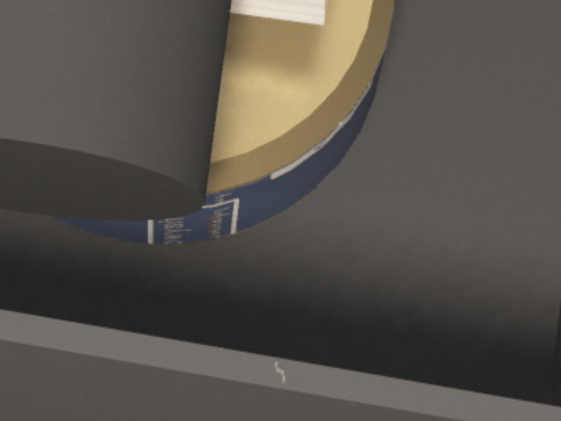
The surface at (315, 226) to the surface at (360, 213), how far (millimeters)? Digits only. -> 9
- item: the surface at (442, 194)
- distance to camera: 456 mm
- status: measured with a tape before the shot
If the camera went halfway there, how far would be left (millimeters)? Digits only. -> 228
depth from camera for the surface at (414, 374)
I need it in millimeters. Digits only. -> 445
